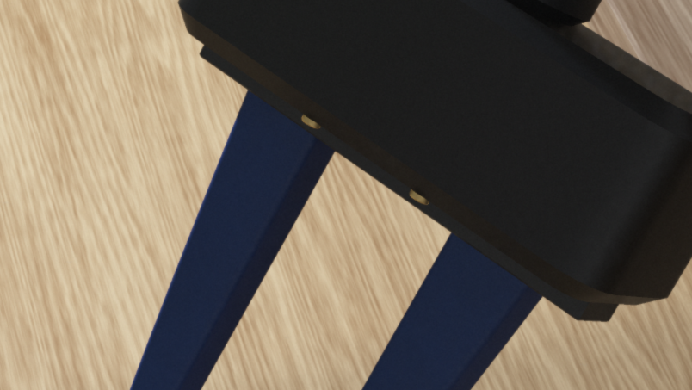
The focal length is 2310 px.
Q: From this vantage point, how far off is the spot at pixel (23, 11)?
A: 211.1 cm
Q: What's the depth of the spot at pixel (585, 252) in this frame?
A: 49.7 cm
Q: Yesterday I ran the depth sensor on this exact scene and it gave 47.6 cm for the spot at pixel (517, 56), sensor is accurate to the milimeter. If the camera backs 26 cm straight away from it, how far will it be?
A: 73.6 cm
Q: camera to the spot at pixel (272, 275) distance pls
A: 179.7 cm
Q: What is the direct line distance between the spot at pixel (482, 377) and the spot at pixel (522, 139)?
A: 128.1 cm
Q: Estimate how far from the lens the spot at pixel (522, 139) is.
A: 47.4 cm
